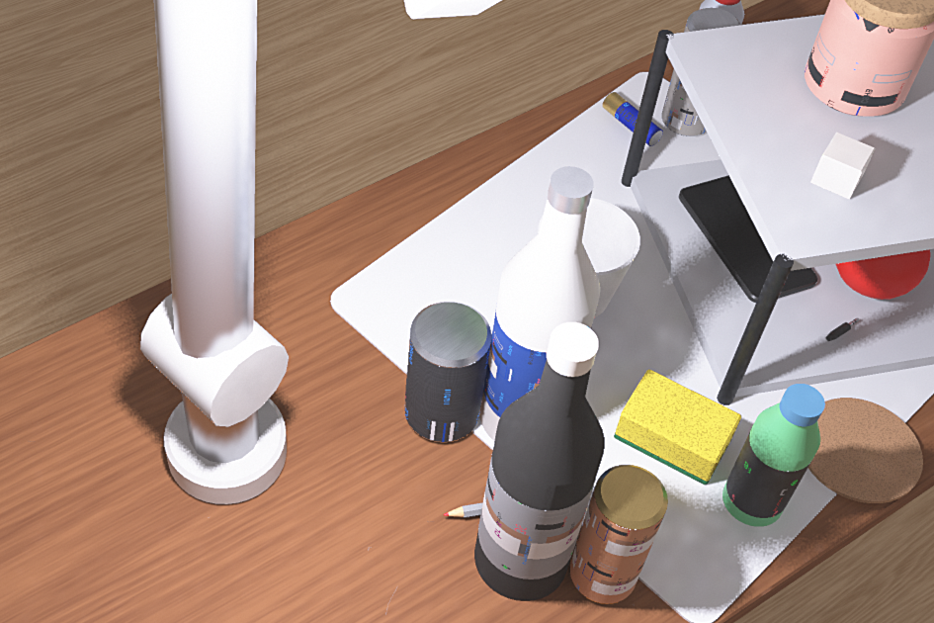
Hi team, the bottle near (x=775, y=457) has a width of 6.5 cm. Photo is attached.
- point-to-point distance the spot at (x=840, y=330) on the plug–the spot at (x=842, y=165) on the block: 27.5 cm
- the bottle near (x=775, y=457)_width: 6.5 cm
